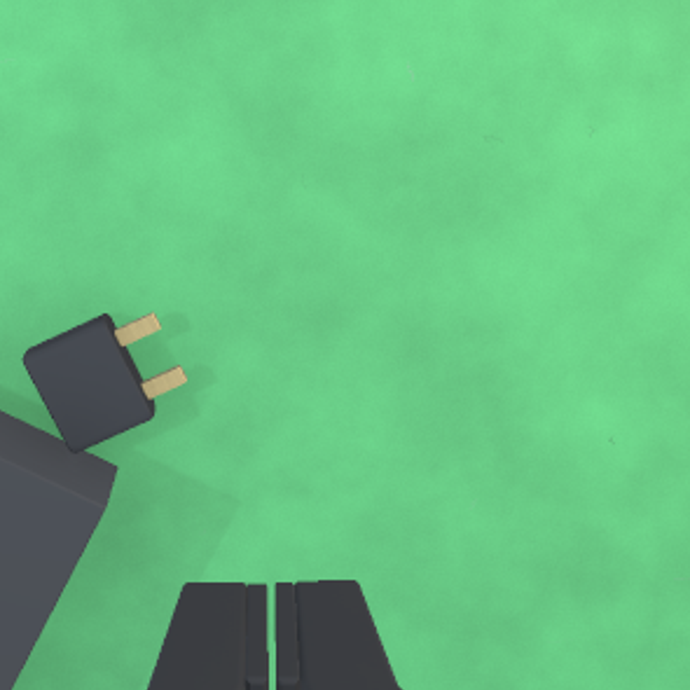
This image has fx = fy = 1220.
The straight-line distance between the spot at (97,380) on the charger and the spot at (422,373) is 12.1 centimetres.
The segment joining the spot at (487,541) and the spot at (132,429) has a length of 14.4 centimetres.
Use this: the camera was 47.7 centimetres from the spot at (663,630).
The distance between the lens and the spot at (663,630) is 47.7 centimetres.
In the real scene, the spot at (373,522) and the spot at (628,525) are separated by 9.6 centimetres, point to point.
